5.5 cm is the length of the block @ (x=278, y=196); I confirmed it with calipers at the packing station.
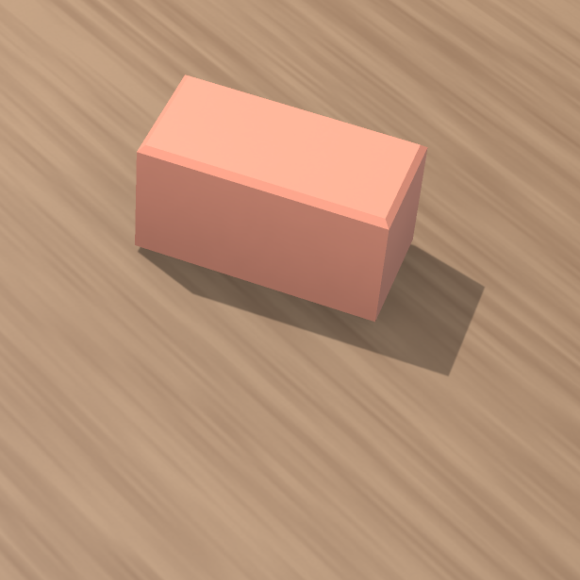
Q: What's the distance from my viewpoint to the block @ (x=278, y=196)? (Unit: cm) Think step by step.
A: Physical size = 5.5 cm (your figure)
Edges: (137, 151), (412, 238)
Size in the image = √((412 - 137)² + (238 - 151)²) = 288 px
Focal length ≈ 1980 px
Distance = focal length × physical size / size in the image = 1980 × 5.5 / 288 = 37.8 cm
